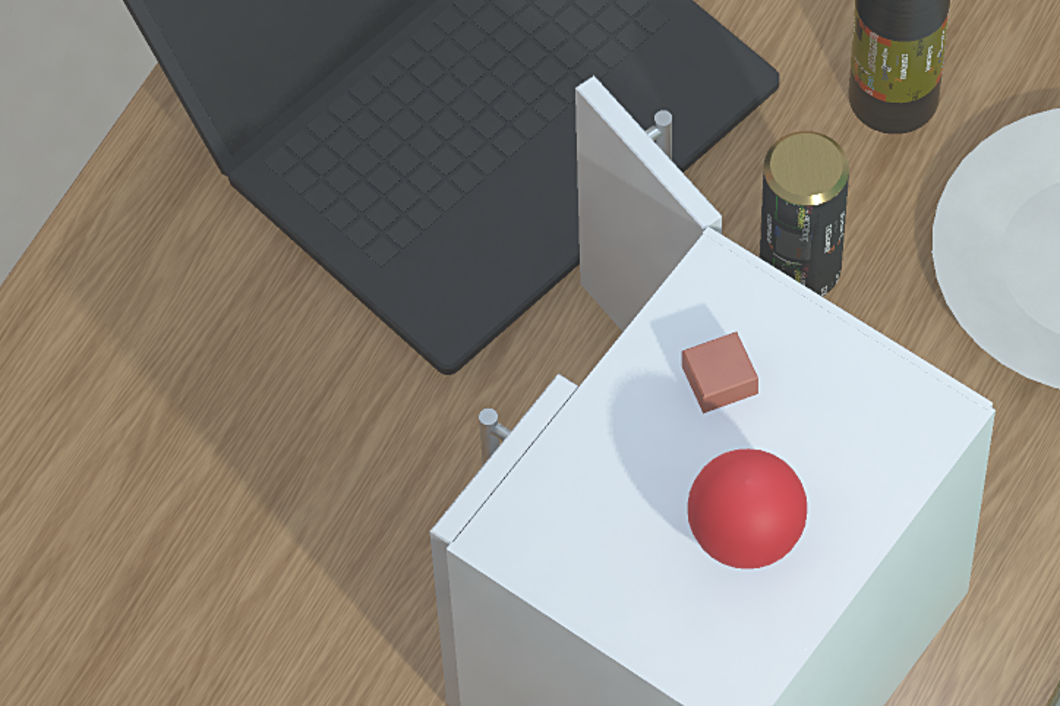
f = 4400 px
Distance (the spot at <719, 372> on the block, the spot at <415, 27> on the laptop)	0.51 m.
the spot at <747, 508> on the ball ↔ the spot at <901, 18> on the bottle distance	0.47 m.
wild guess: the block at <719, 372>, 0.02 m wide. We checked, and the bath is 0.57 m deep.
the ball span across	0.07 m.
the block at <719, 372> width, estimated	0.04 m.
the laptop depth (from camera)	2.91 m.
